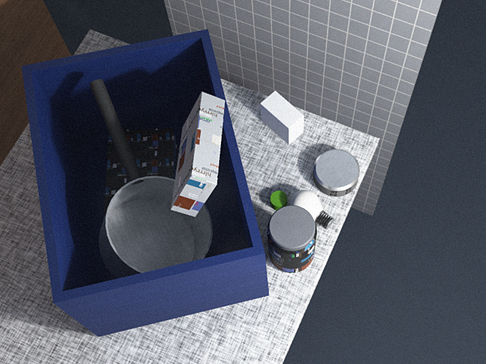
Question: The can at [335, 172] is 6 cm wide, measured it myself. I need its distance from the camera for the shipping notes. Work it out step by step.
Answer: True size = 6.0 cm (from the question)
Edges: (313, 172), (359, 172)
Size in pixels = 359 - 313 = 46 px
Focal length ≈ 630 px
Distance = focal length · true size / size in pixels = 630 · 6.0 / 46 = 82.2 cm
